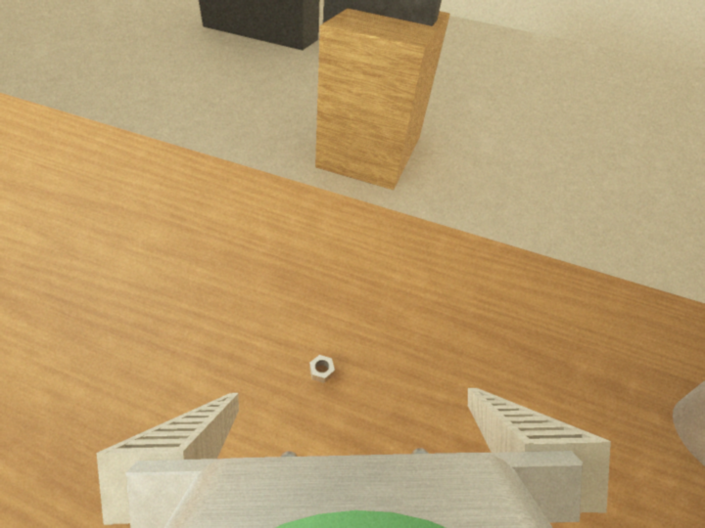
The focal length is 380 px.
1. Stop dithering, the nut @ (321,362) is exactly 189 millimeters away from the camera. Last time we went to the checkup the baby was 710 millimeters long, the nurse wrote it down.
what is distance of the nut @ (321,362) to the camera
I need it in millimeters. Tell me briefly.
Depth: 189 millimeters.
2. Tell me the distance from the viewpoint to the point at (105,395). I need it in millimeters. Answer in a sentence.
It's 171 millimeters away.
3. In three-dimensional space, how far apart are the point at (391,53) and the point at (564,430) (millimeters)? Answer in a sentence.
It comes to 1206 millimeters.
